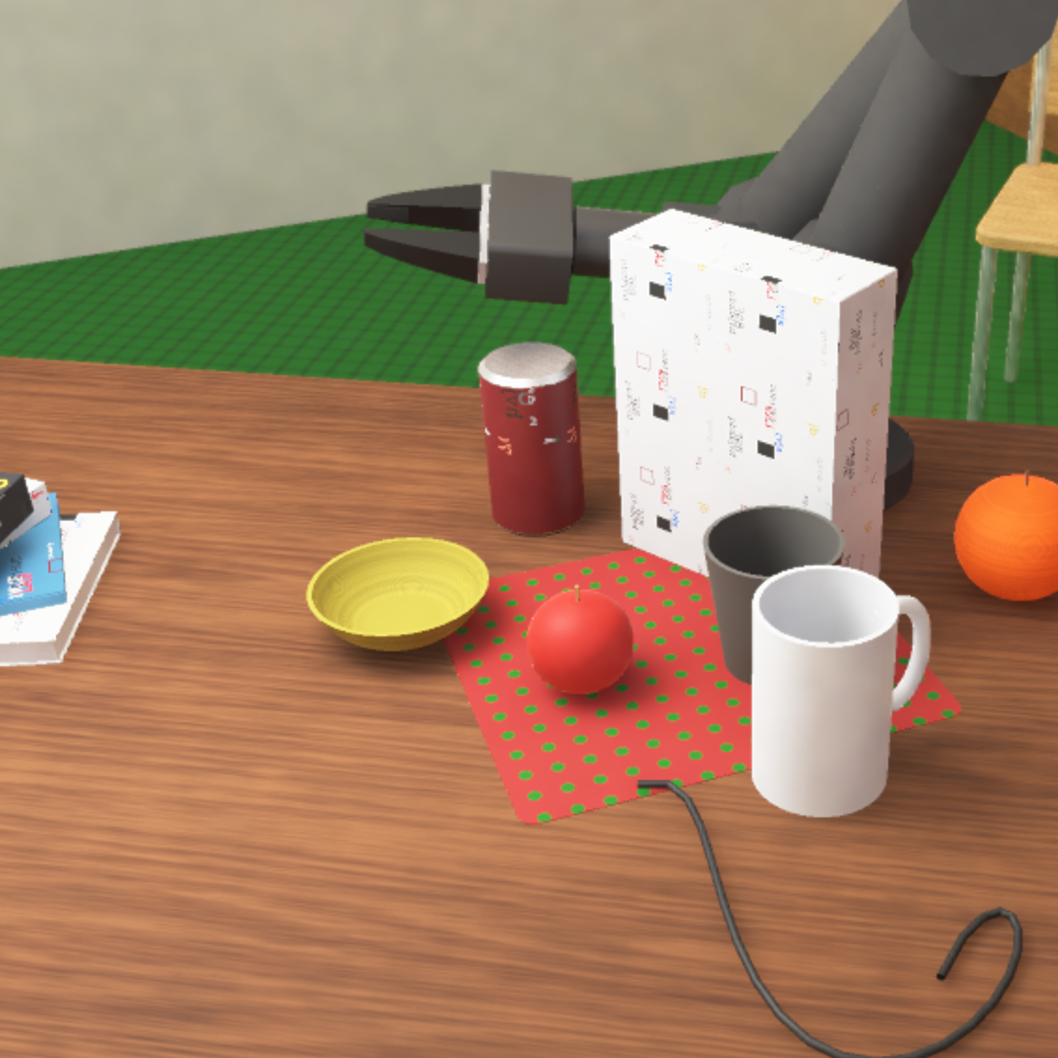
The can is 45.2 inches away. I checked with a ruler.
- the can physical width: 2.8 inches
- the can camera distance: 45.2 inches
